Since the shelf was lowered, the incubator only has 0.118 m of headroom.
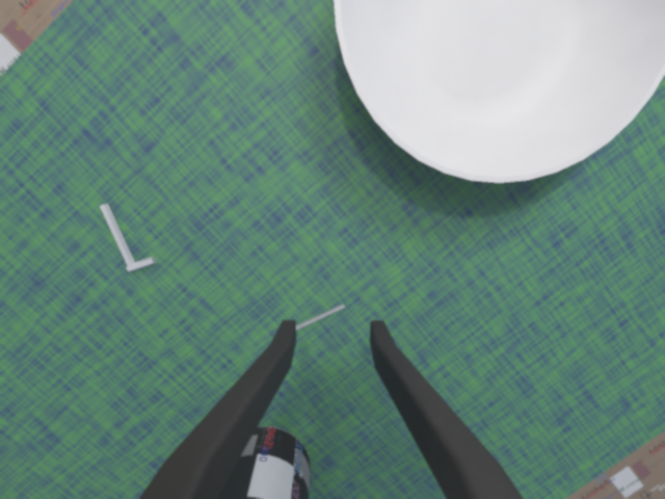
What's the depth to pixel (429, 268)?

About 0.233 m

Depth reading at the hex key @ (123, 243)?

About 0.219 m

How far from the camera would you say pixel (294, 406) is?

About 0.25 m

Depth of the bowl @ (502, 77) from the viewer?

About 0.207 m

